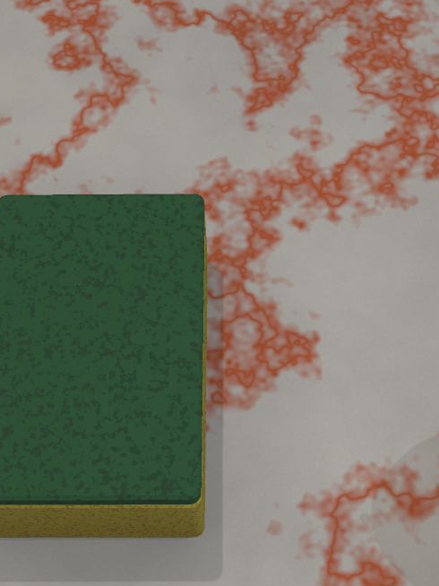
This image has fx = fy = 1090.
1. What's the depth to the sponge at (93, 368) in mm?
around 319mm
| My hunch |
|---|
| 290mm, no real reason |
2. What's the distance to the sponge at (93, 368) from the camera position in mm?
around 319mm
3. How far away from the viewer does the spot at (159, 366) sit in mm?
around 319mm
